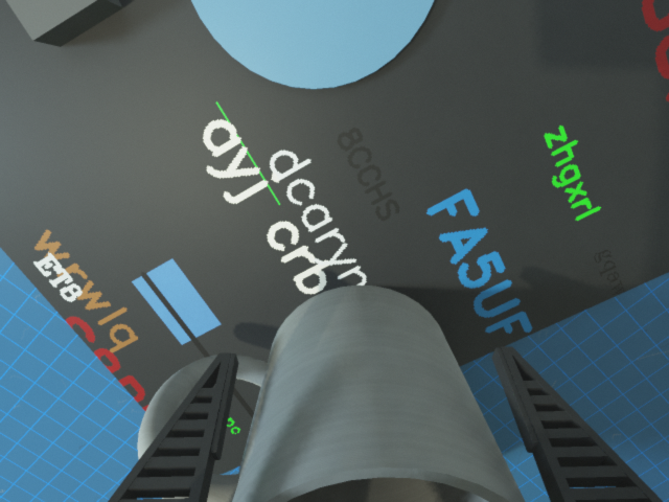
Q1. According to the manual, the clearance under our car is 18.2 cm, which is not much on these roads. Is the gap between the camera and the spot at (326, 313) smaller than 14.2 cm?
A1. Nope

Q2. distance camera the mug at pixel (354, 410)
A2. 11.2 cm

